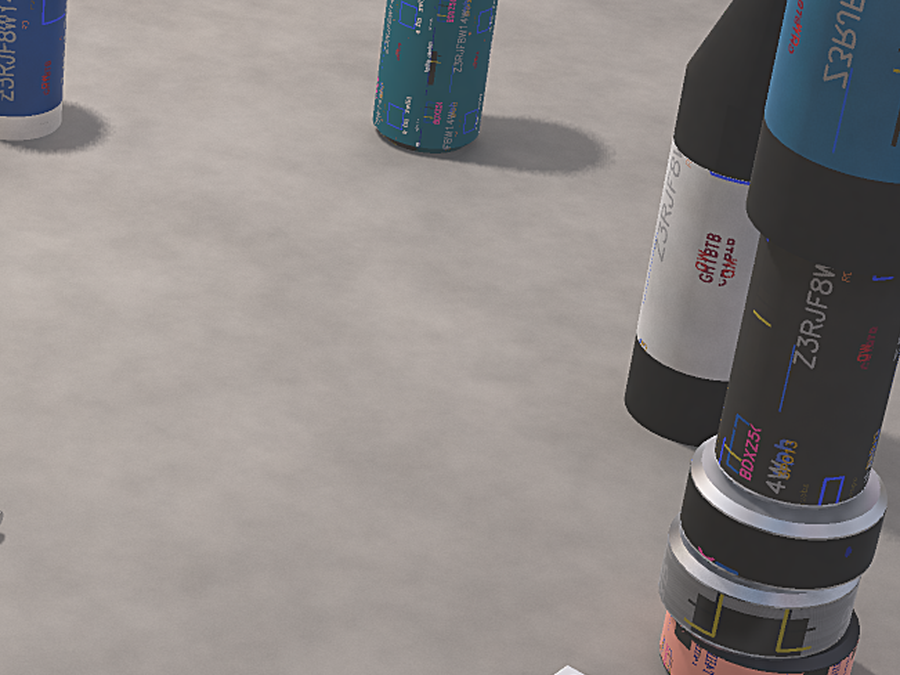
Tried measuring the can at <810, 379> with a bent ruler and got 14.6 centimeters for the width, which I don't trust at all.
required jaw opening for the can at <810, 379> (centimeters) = 6.5
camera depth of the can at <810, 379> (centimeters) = 104.5
